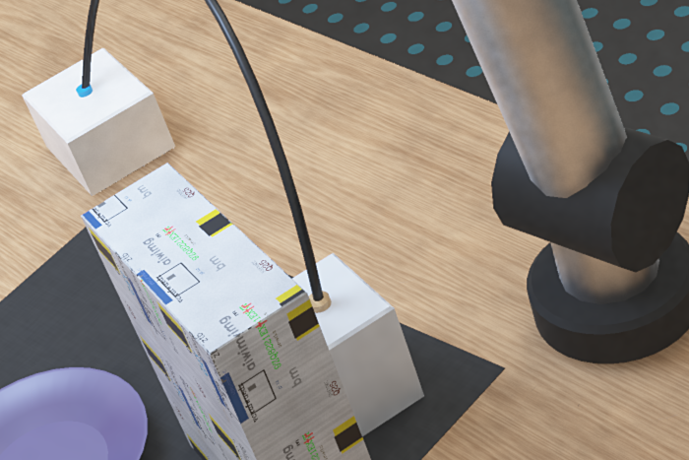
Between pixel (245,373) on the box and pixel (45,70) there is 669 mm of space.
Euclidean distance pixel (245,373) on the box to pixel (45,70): 669 mm
